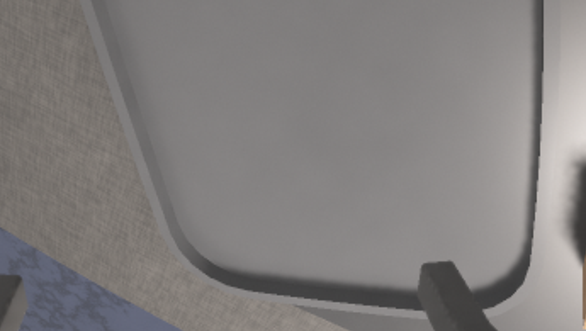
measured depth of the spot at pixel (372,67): 26 cm
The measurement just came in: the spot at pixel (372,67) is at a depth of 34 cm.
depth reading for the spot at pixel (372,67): 34 cm
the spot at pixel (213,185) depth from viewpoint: 43 cm
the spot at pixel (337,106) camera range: 36 cm
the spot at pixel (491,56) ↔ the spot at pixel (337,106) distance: 9 cm
